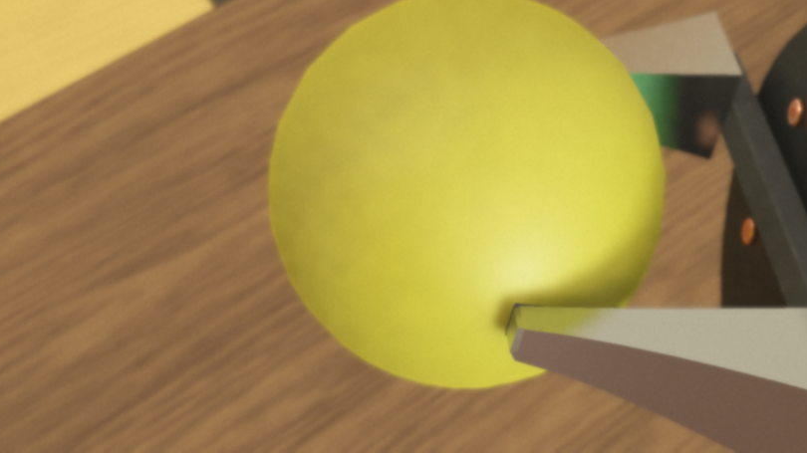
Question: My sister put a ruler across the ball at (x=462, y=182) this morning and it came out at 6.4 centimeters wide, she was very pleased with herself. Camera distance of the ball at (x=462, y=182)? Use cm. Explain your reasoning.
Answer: Real size = 6.4 cm (your figure)
Endpoints: (310, 310), (619, 60)
Apparent size = sqrt((619 - 310)**2 + (310 - 60)**2) = 397 px
Focal length ~ 1800 px
Distance from the camera = focal length * real size / apparent size = 1800 * 6.4 / 397 = 29.0 cm
